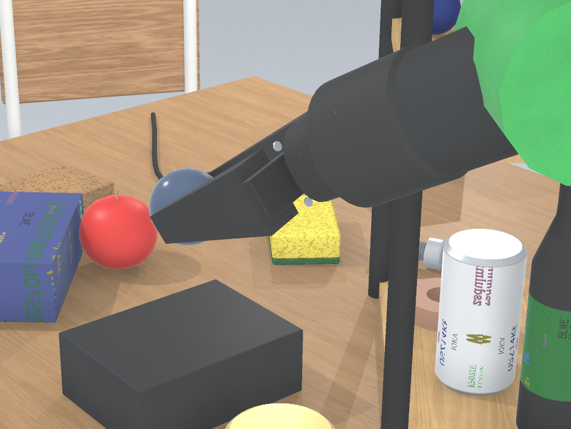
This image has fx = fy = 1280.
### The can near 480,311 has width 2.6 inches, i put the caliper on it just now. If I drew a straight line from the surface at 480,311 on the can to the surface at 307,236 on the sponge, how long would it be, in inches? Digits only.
12.7

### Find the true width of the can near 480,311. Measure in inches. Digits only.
2.6

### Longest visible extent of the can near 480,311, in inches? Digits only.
5.3

